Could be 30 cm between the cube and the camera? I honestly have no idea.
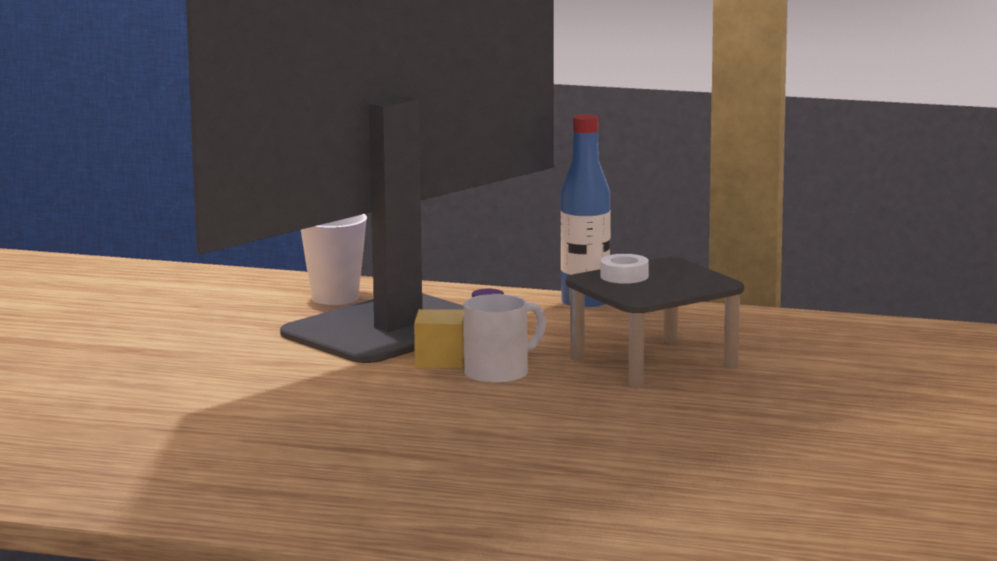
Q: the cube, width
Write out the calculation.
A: Distance ≈ 289.8 cm
Opposite edges: (414, 338), (463, 338)
Span in pixels = 463 − 414 = 49 px
Focal length ≈ 2560 px
Physical span = distance × span in pixels ÷ focal length = 289.8 × 49 ÷ 2560 = 5.5 cm
